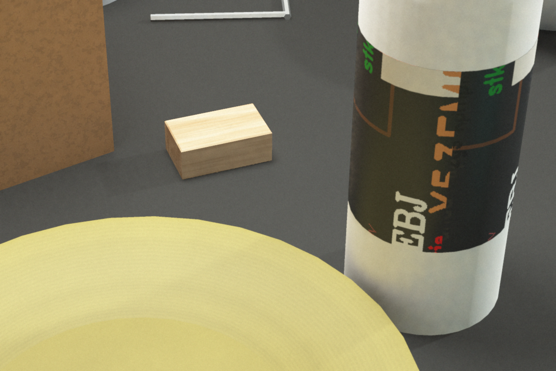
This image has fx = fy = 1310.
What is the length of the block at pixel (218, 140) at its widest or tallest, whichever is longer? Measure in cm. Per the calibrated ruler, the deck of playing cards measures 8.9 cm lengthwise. 4.6 centimetres
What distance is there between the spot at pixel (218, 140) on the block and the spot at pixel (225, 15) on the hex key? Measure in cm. 12.7 centimetres
